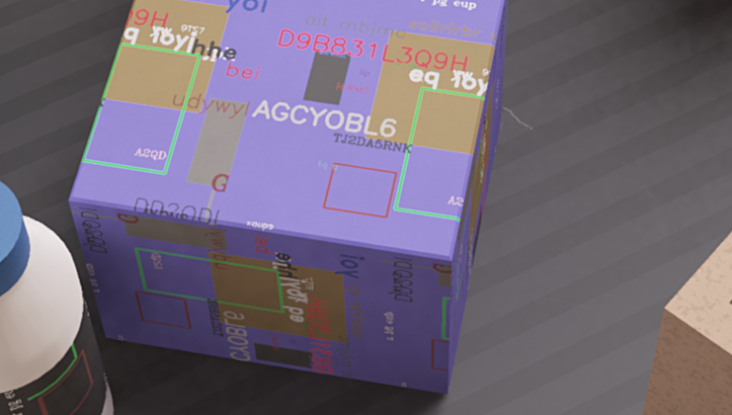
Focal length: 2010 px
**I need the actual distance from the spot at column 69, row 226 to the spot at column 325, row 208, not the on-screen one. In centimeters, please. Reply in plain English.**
Straight line: 12 centimetres.

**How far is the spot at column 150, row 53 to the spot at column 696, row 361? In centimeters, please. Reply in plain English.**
Around 20 centimetres.

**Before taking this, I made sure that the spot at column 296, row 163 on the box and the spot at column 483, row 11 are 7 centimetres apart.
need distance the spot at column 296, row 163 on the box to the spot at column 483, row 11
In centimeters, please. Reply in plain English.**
Straight line: 7 centimetres.

